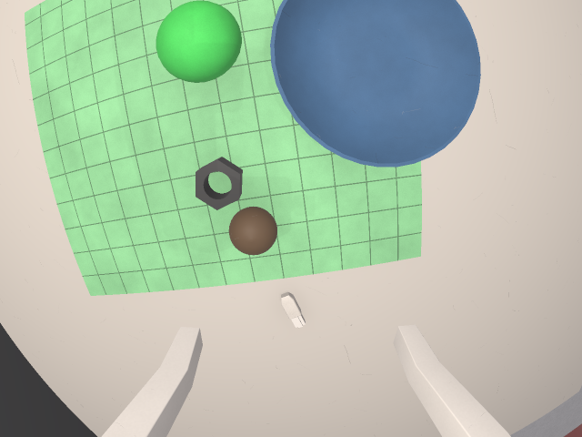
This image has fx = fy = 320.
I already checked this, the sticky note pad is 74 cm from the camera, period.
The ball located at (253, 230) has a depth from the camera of 25.7 cm.
